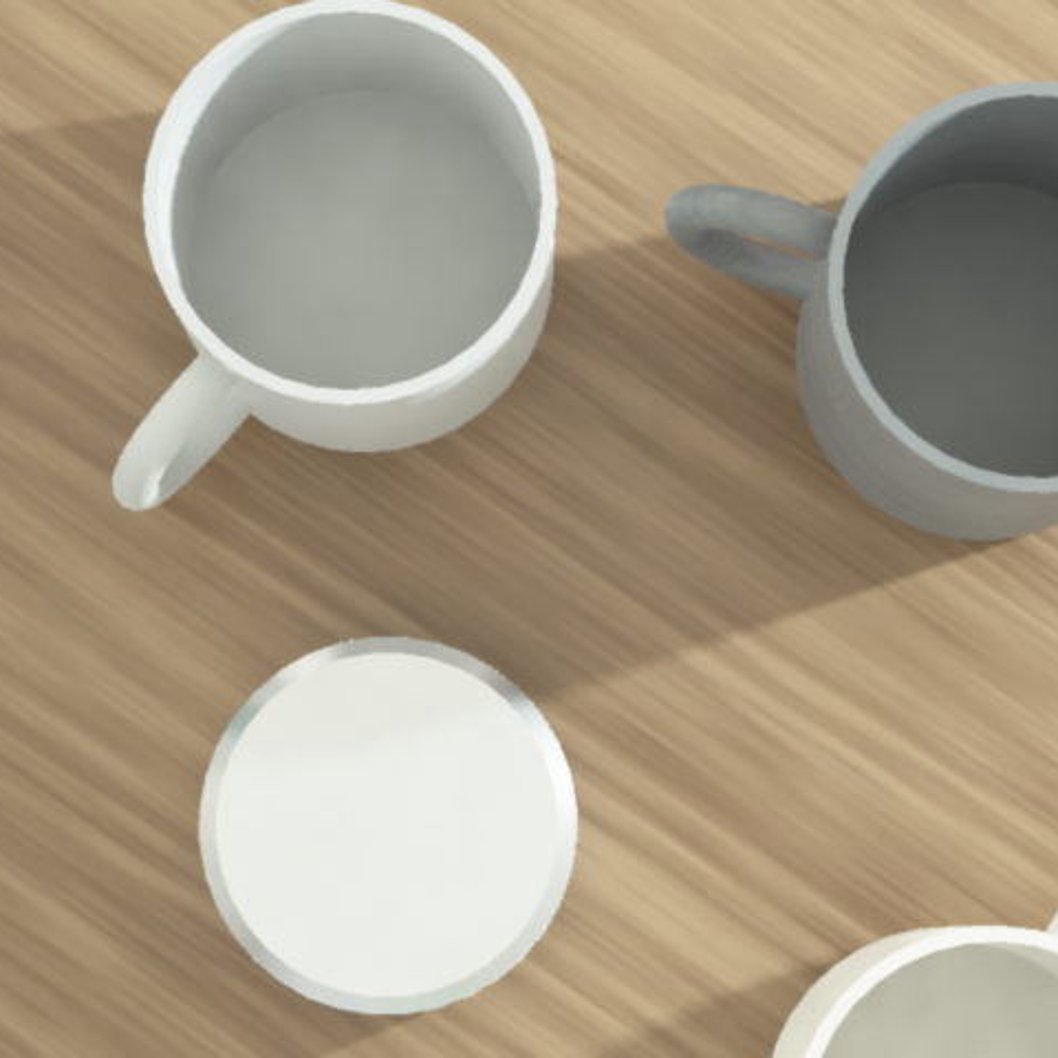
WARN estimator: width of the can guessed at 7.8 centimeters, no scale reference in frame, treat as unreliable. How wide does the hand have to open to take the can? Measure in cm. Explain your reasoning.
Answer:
Depth: about 84.7 cm
Edges: (201, 825), (574, 825)
Apparent span = 574 - 201 = 373 px
Focal length: about 3770 px
True span = depth * apparent span / focal length = 84.7 * 373 / 3770 = 8.4 cm
